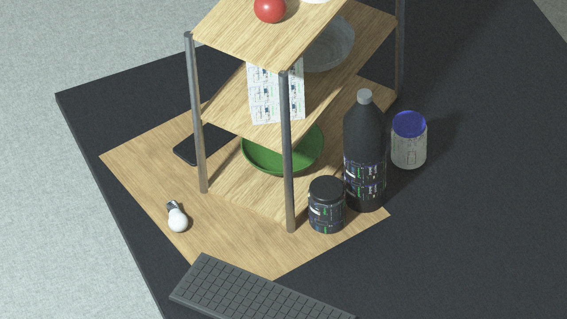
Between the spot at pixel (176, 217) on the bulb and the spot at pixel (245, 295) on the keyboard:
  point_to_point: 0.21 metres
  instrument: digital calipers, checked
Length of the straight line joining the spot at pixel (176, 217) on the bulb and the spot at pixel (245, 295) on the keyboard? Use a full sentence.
The vector from the spot at pixel (176, 217) on the bulb to the spot at pixel (245, 295) on the keyboard has a length of 0.21 metres.
